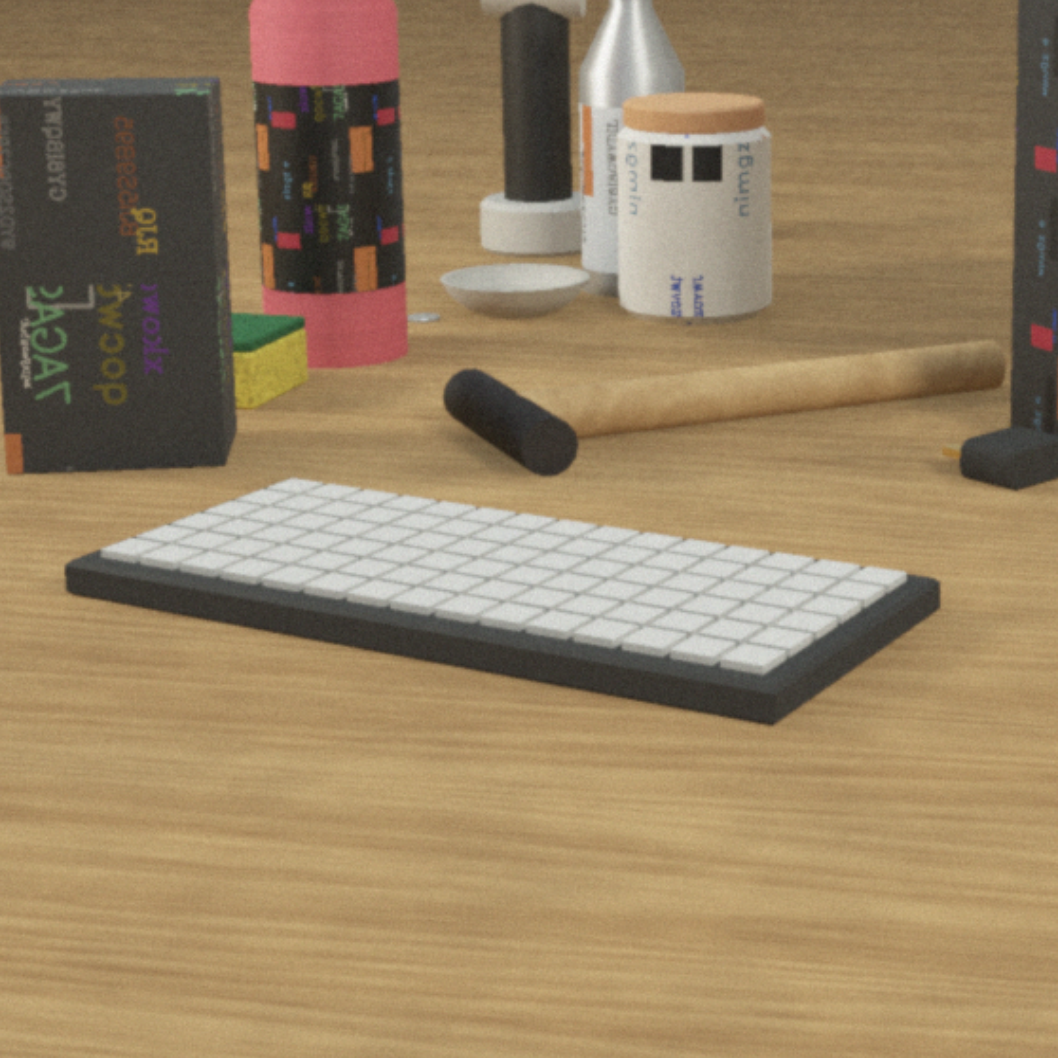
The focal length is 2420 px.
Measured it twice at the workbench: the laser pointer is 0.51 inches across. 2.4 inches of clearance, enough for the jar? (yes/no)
No

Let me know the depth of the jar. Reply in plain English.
About 54.1 inches from the camera.

